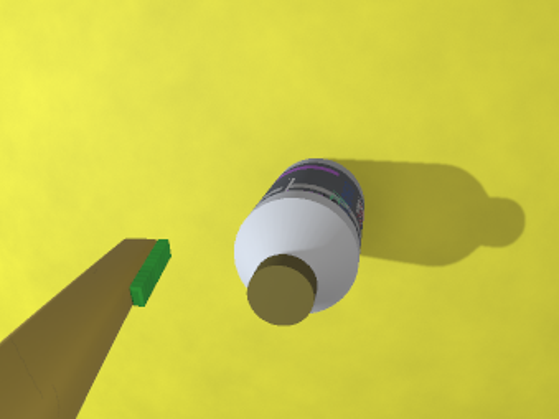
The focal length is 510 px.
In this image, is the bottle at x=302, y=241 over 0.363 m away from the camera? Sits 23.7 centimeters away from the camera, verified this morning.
no
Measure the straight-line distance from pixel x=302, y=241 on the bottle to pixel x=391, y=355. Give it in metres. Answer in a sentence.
I get 0.189 m.
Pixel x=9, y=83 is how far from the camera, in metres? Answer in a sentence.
The depth is 0.374 m.
